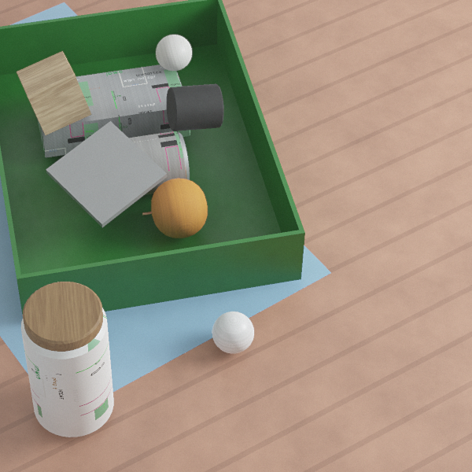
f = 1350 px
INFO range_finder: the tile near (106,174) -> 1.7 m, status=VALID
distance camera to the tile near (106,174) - 1.7 m
